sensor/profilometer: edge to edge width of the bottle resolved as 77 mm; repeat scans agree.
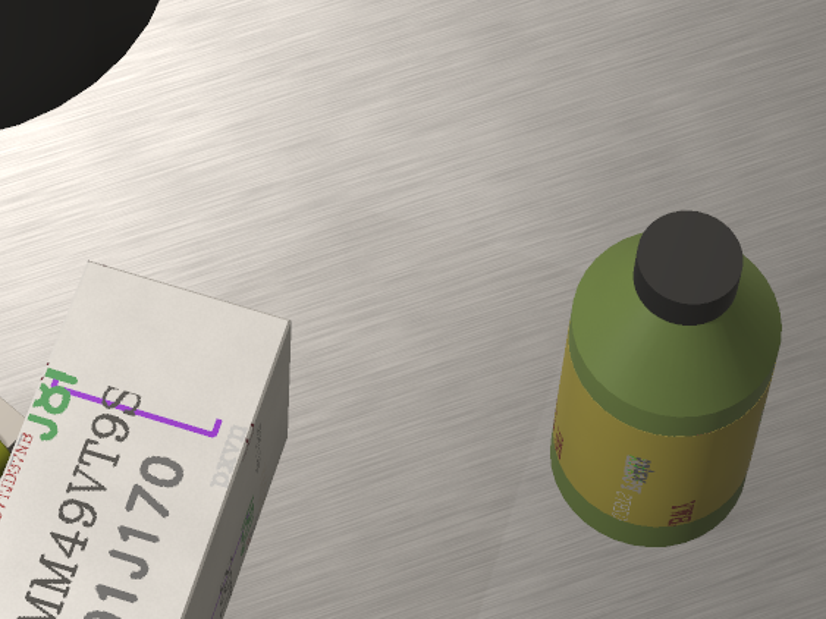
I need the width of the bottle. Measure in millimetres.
77 mm.
